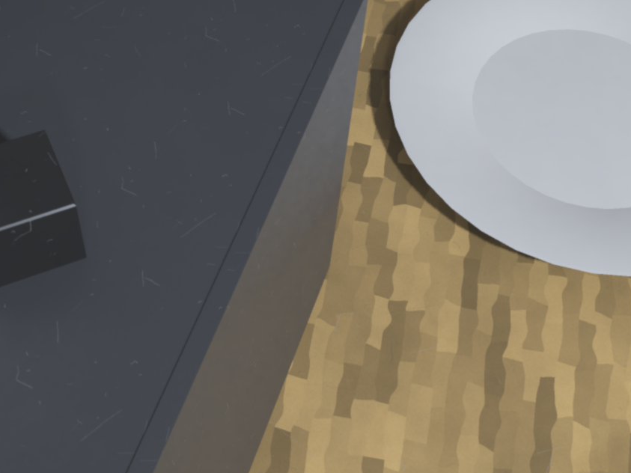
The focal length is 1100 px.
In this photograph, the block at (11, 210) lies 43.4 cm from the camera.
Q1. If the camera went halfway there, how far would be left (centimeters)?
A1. 21.7 centimeters

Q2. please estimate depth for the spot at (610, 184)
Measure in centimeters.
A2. approx. 85.9 centimeters

